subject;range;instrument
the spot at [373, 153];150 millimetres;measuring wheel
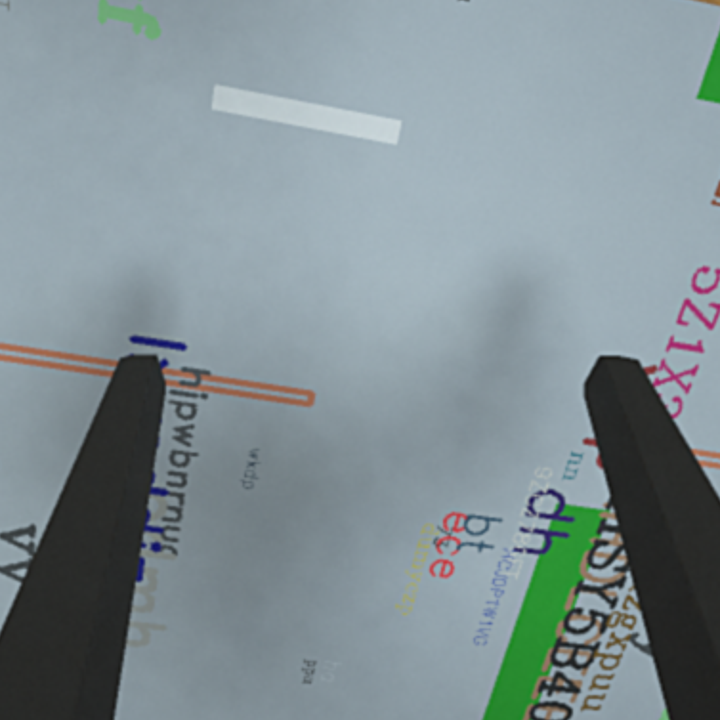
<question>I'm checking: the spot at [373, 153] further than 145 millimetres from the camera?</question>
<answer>Yes</answer>
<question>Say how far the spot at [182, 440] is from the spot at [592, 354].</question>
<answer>I get 108 millimetres.</answer>
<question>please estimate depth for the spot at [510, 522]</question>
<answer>190 millimetres.</answer>
